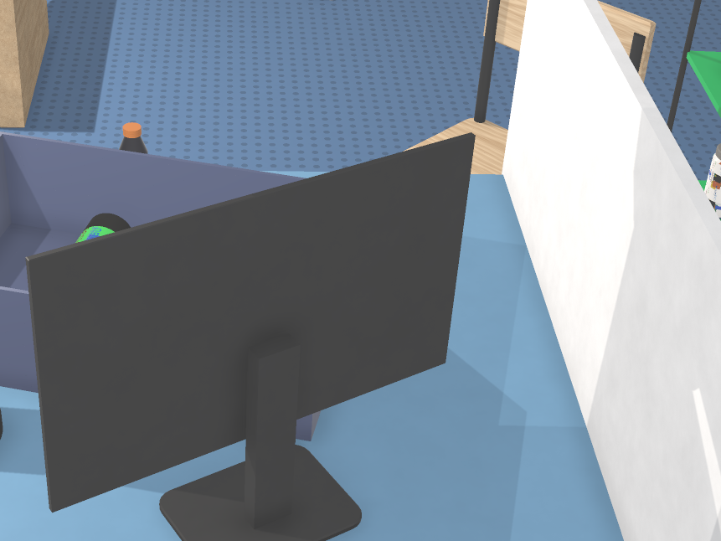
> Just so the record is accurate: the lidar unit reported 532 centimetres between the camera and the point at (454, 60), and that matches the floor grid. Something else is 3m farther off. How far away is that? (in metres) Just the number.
8.32
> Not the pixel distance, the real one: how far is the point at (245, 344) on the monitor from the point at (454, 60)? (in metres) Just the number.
3.72
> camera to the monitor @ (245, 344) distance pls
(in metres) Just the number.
1.76
